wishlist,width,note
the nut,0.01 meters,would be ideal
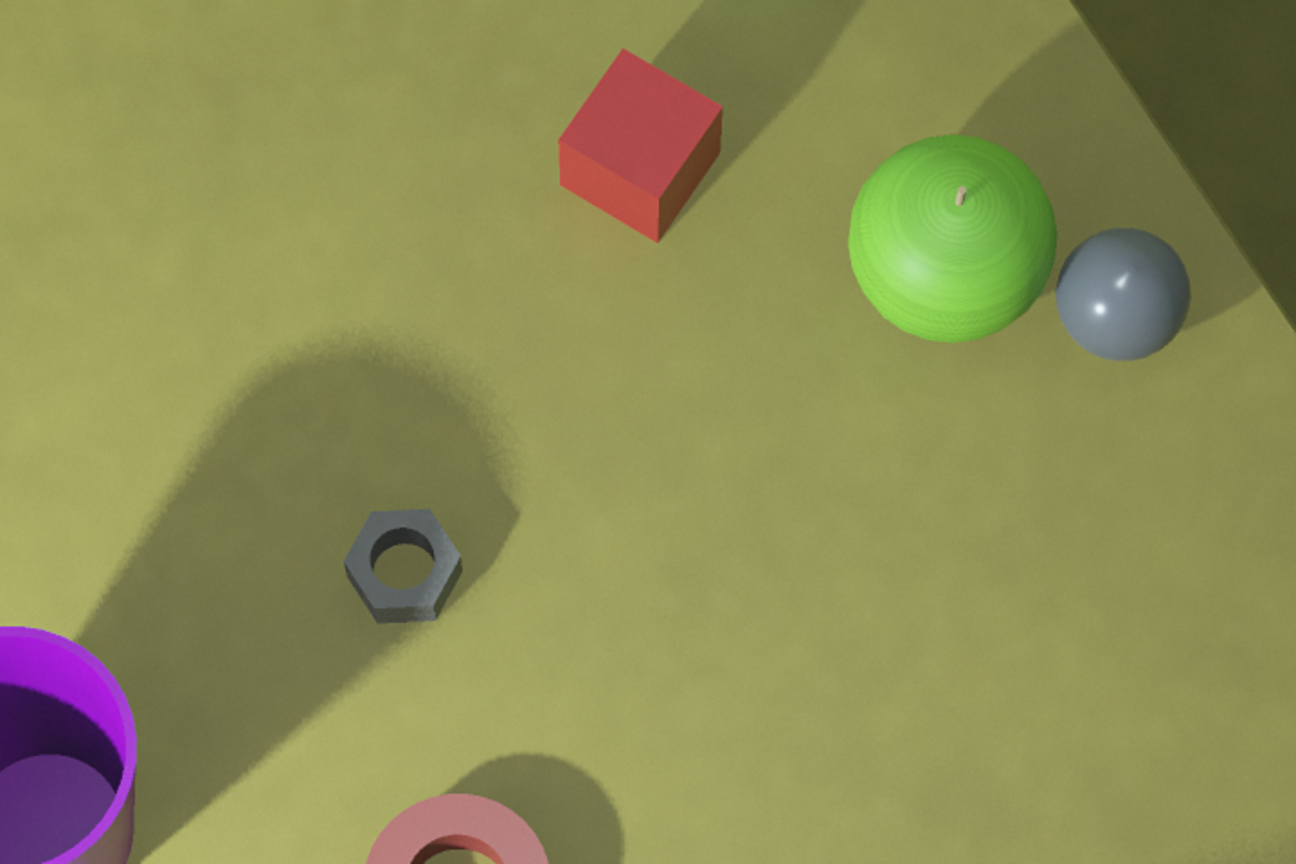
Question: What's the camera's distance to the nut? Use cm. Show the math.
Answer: Physical size ≈ 3.7 cm
Edge pixels: (344, 566), (461, 566)
Size in the image = 461 - 344 = 117 px
Focal length ≈ 4210 px
Distance = focal length · physical size / size in the image = 4210 · 3.7 / 117 = 133.1 cm
